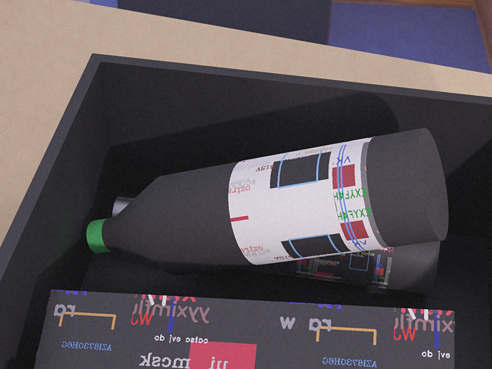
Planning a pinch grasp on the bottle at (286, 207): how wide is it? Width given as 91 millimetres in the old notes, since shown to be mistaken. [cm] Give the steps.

Depth ≈ 73.5 cm
Opposite edges: (256, 158), (275, 262)
Apparent size = sqrt((275 - 256)^2 + (262 - 158)^2) = 106 px
Focal length ≈ 900 px
True size = depth * apparent size / focal length = 73.5 * 106 / 900 = 8.7 cm
